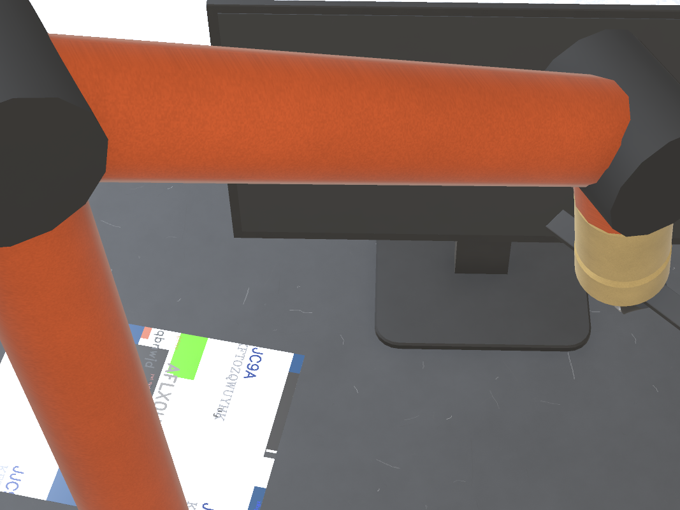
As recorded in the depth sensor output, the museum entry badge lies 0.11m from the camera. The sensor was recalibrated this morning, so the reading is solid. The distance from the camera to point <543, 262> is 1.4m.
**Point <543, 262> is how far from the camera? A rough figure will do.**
1.4m

